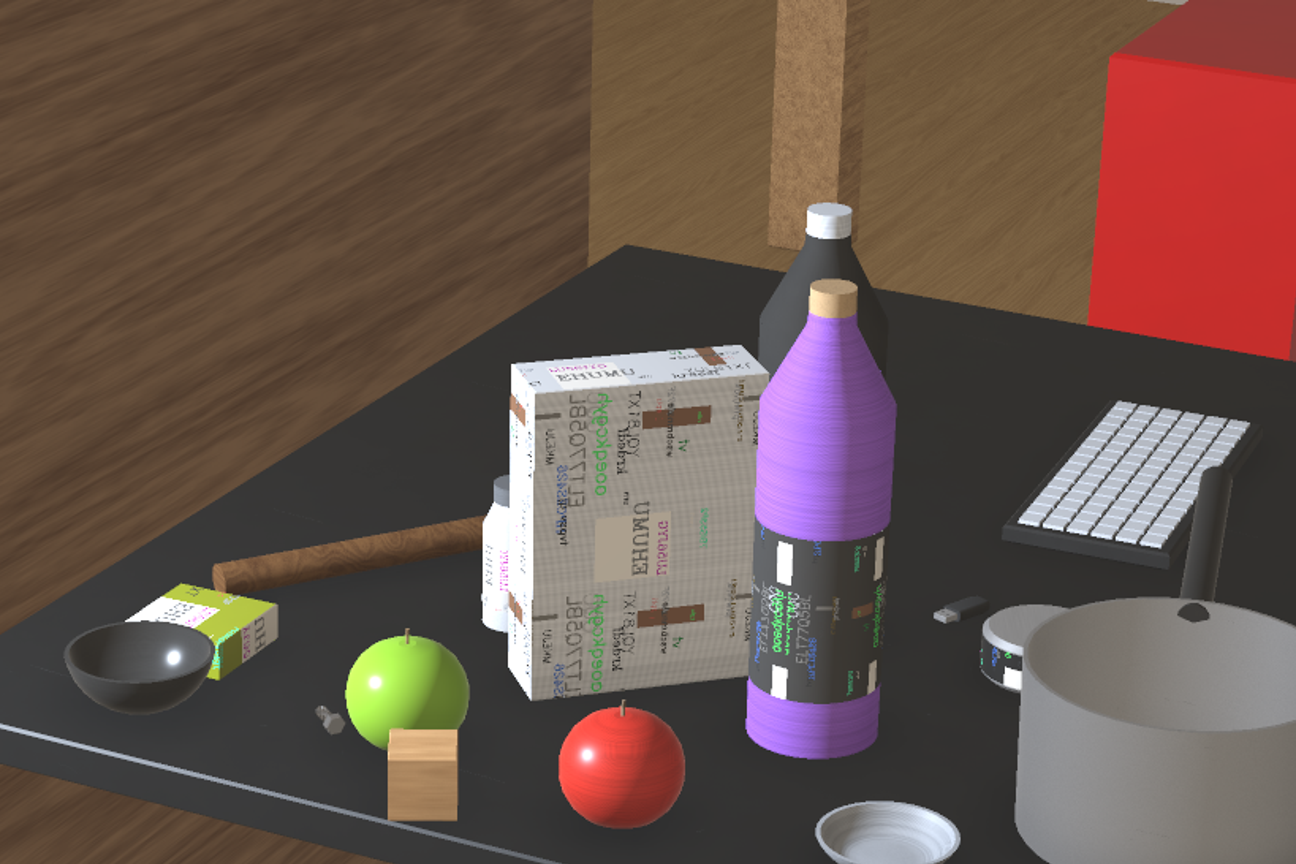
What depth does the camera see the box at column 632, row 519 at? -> 2.3 meters
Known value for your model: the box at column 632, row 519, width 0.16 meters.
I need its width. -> 0.16 meters
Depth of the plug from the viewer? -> 2.4 meters
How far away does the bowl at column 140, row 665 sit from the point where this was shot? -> 2.27 meters
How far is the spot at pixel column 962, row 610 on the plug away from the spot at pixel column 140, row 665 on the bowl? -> 0.57 meters
